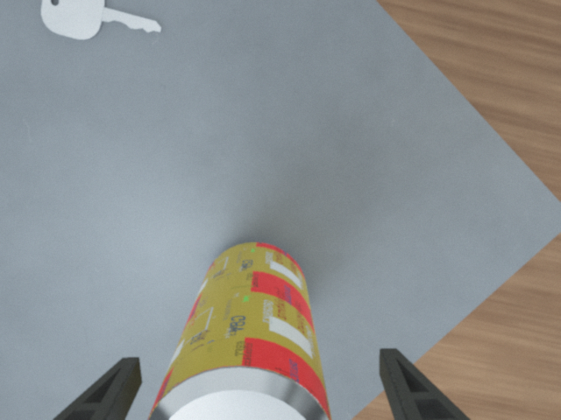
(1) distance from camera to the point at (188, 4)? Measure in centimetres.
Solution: 23.6 cm
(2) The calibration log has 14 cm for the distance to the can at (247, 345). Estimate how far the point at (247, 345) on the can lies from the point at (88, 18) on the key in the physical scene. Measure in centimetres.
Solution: 17 cm
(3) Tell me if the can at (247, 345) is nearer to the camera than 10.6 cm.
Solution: No
